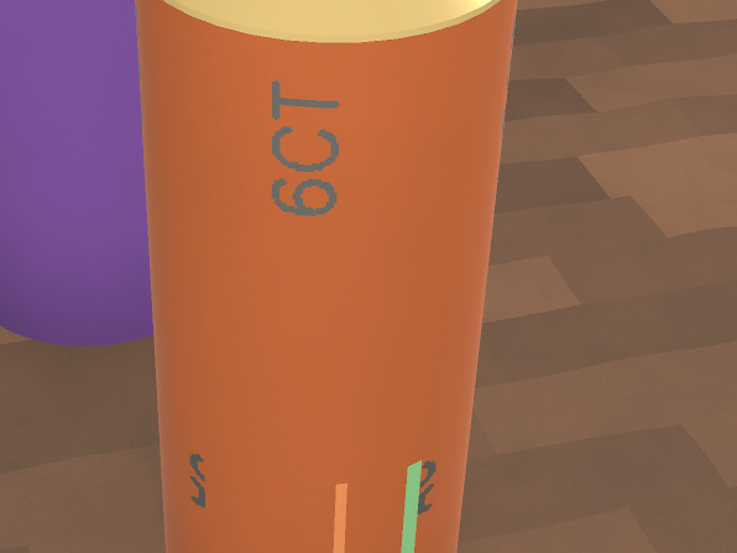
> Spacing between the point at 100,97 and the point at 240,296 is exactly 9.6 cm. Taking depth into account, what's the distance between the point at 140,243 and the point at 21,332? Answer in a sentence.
I get 4 cm.
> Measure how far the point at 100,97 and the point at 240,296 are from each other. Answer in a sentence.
It's 9.6 cm, as stated.
